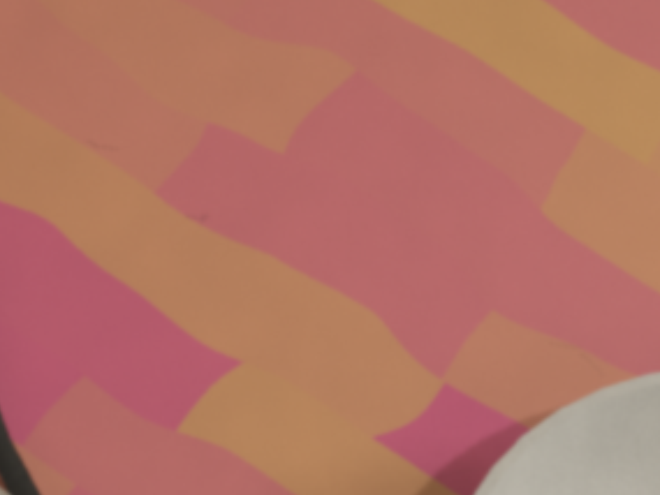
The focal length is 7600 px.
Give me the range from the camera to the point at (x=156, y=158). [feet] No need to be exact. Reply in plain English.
Depth: 6ft.
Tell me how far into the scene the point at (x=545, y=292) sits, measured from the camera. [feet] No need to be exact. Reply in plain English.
About 6ft from the camera.
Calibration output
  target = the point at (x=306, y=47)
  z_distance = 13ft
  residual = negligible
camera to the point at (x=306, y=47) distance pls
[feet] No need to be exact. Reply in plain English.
From what you told me, 13ft.
